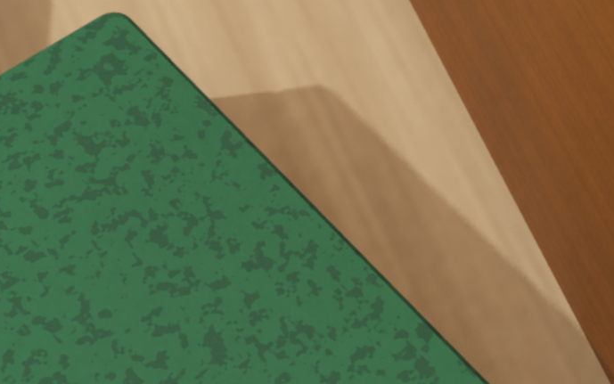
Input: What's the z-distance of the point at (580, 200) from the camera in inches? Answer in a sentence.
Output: The camera sees the point at (580, 200) at a depth of 7.7 in.
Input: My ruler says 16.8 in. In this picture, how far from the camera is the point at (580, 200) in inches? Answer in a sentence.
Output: The z-distance from the camera to the point at (580, 200) is 16.8 in.
